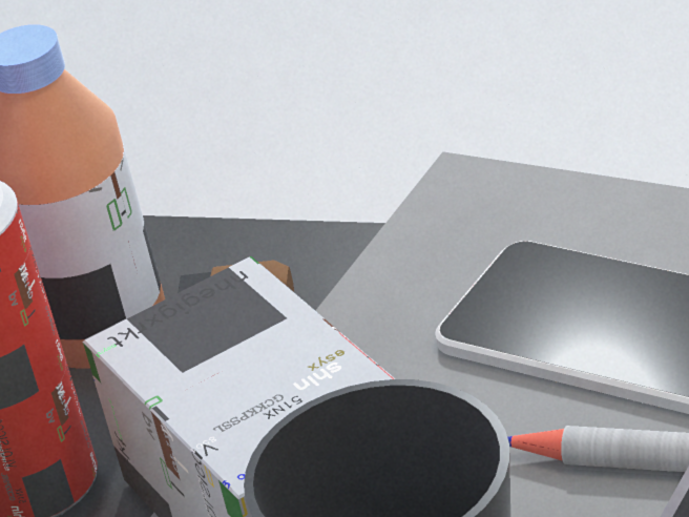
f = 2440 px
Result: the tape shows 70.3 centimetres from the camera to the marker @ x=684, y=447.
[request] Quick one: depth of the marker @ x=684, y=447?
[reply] 70.3 centimetres.
